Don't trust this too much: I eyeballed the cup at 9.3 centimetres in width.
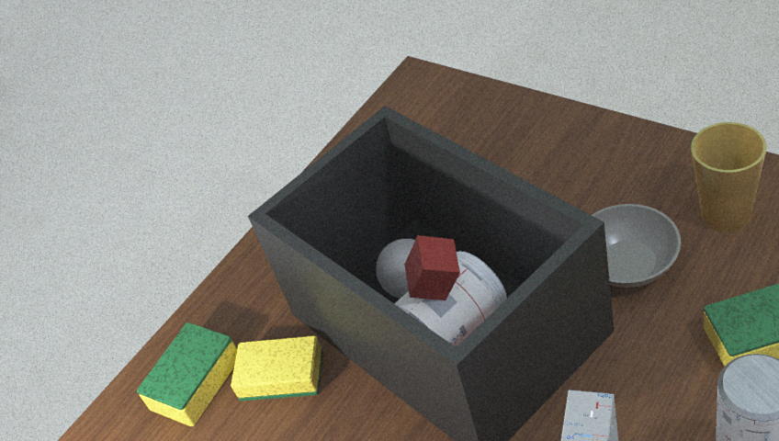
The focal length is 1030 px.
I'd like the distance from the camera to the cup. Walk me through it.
Physical size ≈ 6.7 cm
Edges: (695, 169), (758, 184)
Size in the image = √((758 − 695)² + (184 − 169)²) = 65 px
Distance from the camera = focal length × physical size ÷ size in the image = 1030 × 6.7 ÷ 65 = 106.2 cm
